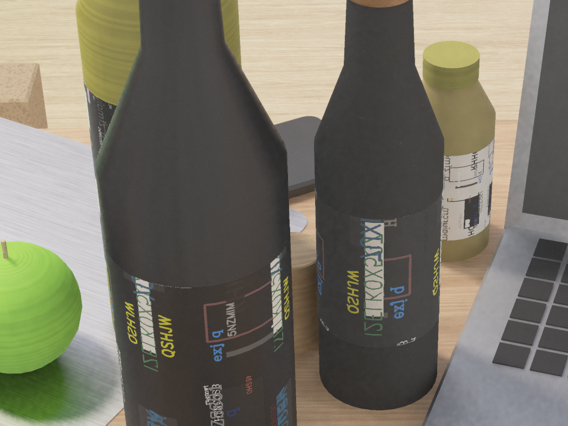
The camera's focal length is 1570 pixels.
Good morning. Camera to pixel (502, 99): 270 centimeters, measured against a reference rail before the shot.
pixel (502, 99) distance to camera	270 centimeters.
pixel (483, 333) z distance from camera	81.9 centimeters.
